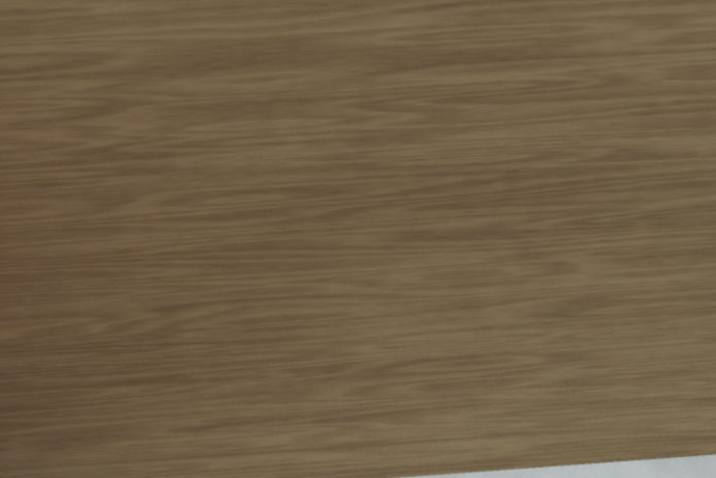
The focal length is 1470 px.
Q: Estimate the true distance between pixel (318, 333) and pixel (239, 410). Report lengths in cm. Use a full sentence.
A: Pixel (318, 333) and pixel (239, 410) are 7.5cm apart.
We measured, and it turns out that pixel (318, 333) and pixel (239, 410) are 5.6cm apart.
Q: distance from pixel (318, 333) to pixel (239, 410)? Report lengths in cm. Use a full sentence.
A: From pixel (318, 333) to pixel (239, 410) it is 5.6cm.
